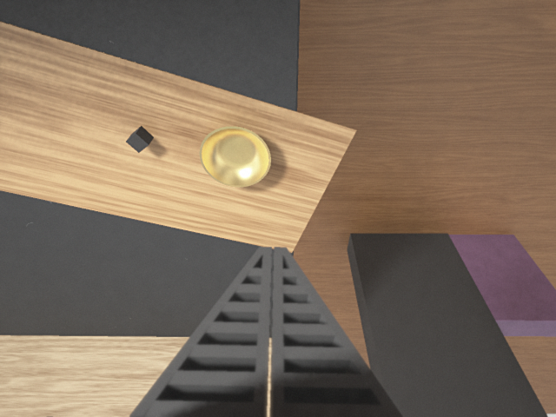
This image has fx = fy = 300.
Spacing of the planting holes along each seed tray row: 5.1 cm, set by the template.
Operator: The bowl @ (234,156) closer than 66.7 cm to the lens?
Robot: yes
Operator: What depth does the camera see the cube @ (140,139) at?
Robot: 38.3 cm
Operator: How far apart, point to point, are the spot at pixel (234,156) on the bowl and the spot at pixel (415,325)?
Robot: 126.3 cm
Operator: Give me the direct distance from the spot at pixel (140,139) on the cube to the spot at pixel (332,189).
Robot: 123.5 cm
